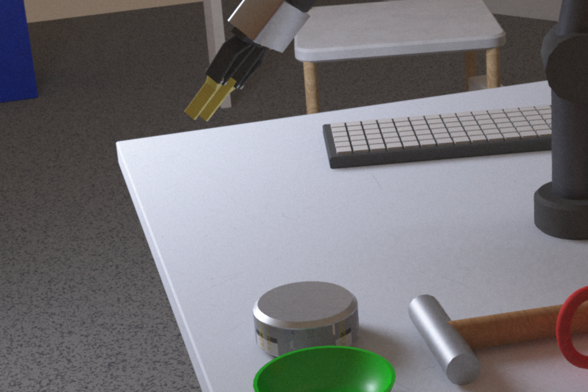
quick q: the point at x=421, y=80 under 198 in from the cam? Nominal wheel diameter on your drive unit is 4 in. yes
